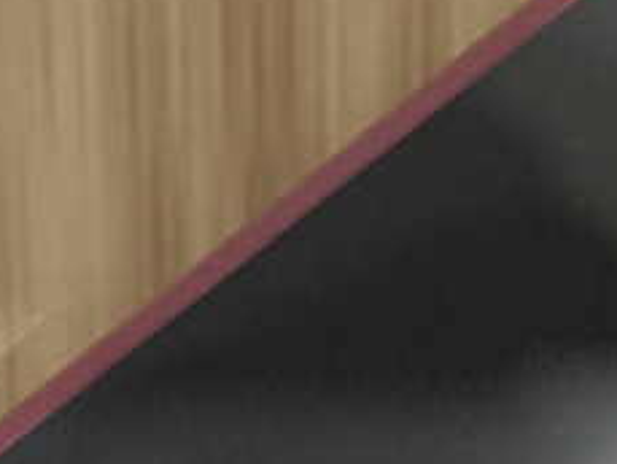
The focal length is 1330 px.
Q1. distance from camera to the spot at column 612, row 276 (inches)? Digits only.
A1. 5

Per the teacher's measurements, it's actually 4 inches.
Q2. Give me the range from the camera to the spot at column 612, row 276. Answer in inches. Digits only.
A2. 4

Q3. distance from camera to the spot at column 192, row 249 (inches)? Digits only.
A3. 4

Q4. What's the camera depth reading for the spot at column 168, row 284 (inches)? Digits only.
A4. 4

